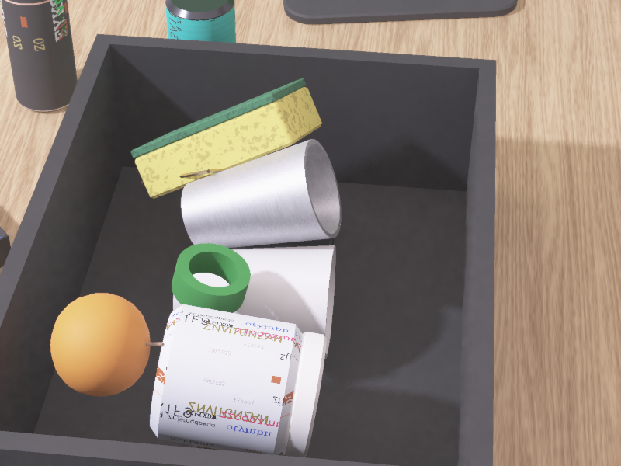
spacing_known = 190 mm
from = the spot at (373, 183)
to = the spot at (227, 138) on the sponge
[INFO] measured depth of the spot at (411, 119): 1029 mm
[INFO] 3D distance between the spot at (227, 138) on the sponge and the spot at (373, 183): 190 mm
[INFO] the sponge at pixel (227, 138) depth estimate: 918 mm
